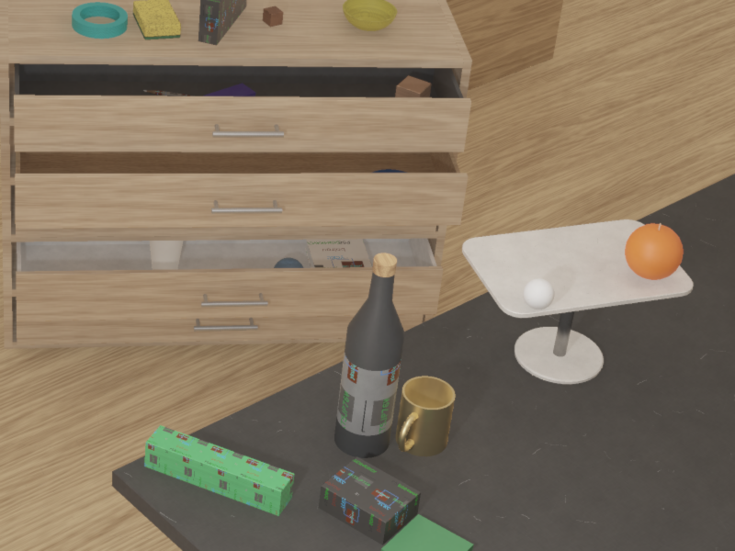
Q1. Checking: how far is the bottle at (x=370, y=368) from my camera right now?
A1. 2.34 m, roughly.

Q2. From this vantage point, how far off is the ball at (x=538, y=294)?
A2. It's 2.43 m away.

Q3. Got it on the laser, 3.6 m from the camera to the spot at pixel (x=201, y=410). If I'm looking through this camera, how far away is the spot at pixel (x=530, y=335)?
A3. It's 2.68 m away.

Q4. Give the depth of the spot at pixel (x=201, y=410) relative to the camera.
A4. Depth: 3.6 m.

